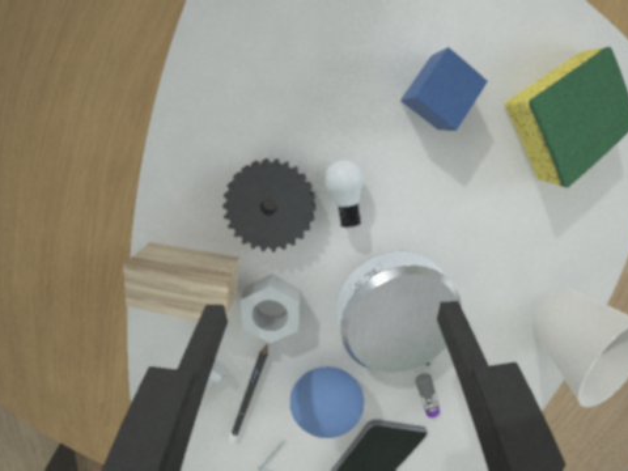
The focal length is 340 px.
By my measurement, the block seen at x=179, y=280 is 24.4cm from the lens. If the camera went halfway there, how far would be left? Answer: 12.2cm
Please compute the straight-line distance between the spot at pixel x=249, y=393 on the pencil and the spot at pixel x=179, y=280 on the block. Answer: 16.7cm
